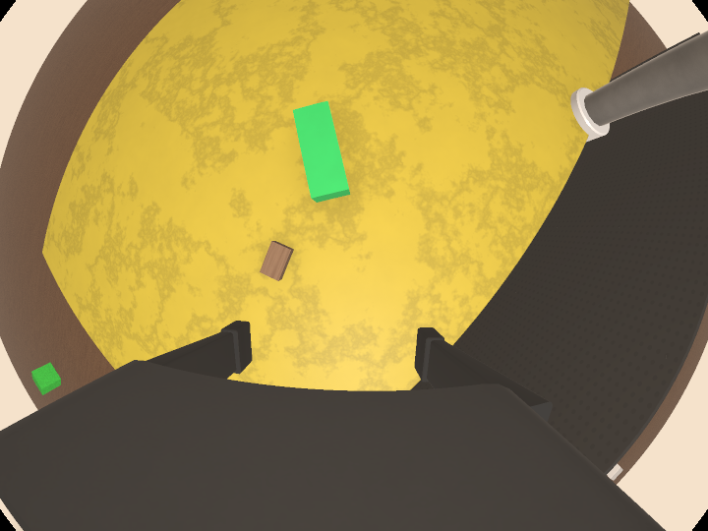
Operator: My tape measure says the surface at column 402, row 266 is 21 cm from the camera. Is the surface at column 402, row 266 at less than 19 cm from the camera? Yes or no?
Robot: no
